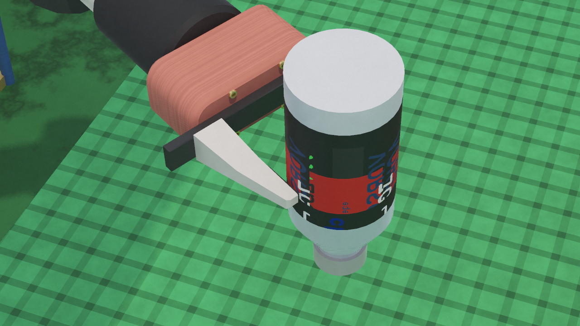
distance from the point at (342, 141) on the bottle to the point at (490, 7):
2102 mm
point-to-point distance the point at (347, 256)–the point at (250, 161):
81 mm
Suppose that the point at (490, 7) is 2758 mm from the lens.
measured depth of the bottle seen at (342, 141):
562 mm
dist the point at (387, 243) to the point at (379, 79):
1681 mm
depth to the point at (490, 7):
2758 mm
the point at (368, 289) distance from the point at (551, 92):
711 mm
